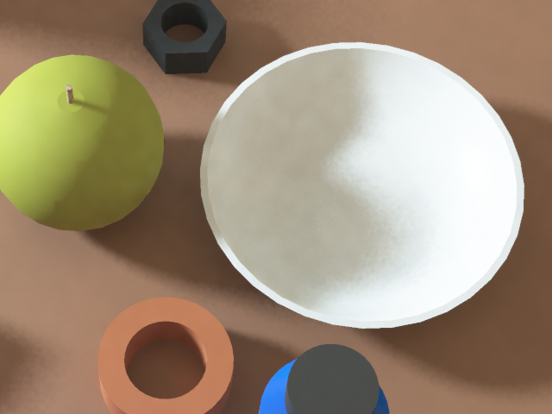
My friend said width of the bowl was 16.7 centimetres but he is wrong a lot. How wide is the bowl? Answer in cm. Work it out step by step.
Depth ≈ 56.3 cm
Edges: (201, 185), (523, 185)
Size in the image = 523 − 201 = 322 px
Focal length ≈ 1390 px
Real size = depth × size in the image ÷ focal length = 56.3 × 322 ÷ 1390 = 13.0 cm
